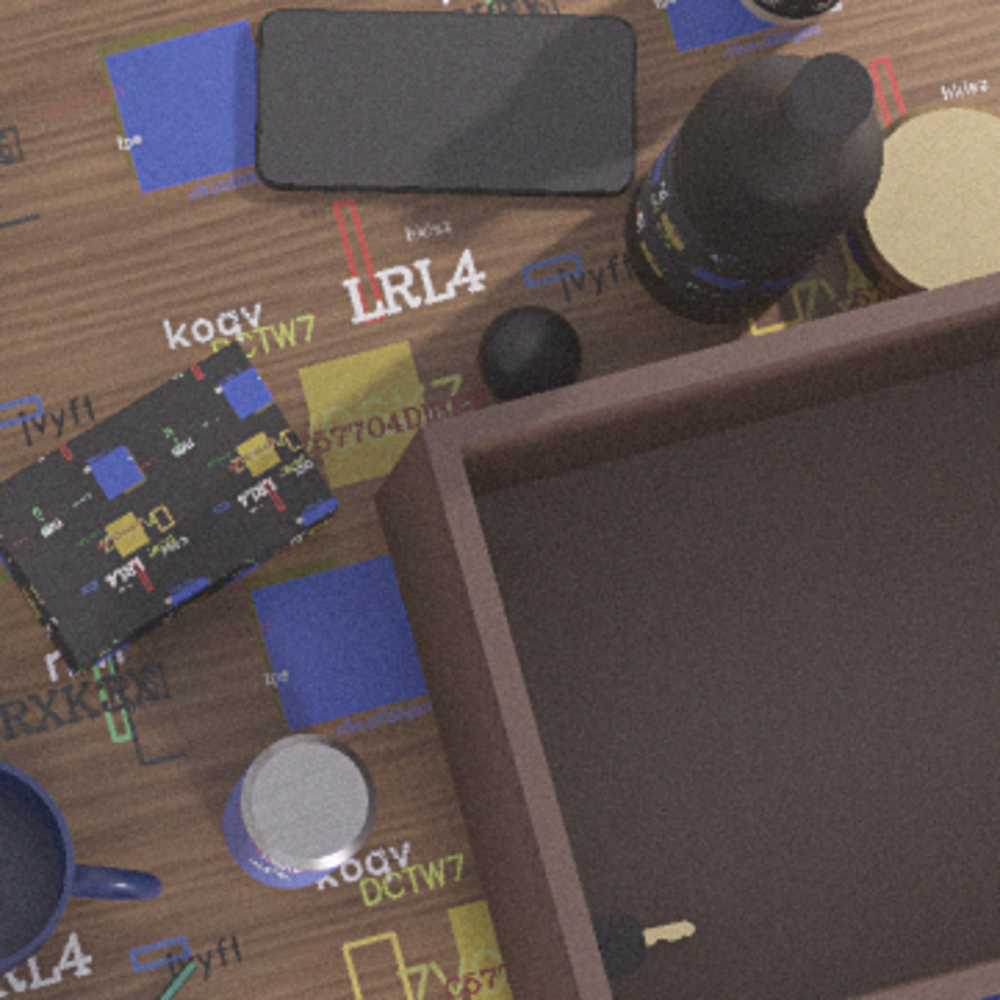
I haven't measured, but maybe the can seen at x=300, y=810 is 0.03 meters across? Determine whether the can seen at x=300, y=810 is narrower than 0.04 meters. No.
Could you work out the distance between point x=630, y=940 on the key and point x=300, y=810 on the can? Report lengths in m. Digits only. 0.2
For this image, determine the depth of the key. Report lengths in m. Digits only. 2.33
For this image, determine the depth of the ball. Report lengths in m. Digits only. 2.32
